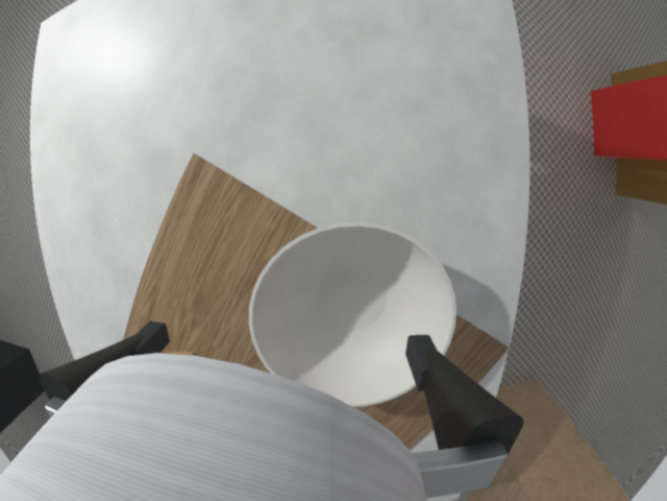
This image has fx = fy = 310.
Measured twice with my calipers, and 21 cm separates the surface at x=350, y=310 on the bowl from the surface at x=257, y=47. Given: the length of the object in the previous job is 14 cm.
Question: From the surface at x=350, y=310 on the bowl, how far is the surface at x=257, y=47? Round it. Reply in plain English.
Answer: Straight-line distance, the surface at x=350, y=310 on the bowl to the surface at x=257, y=47: 21 cm.

